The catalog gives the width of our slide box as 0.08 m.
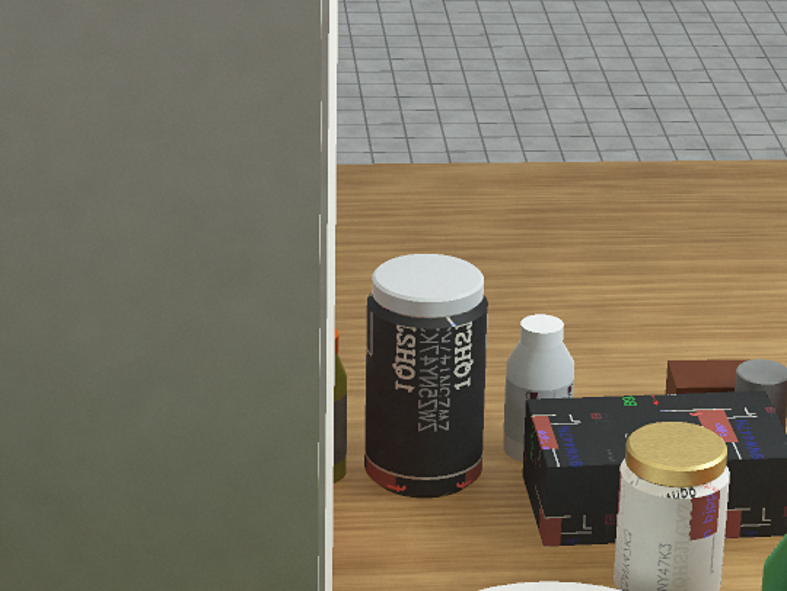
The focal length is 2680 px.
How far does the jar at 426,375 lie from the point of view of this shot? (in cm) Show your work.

Physical size ≈ 8.0 cm
Edges: (366, 374), (484, 378)
Size in the image = √((484 − 366)² + (378 − 374)²) = 118 px
Distance from the camera = focal length × physical size / size in the image = 2680 × 8.0 / 118 = 181.7 cm
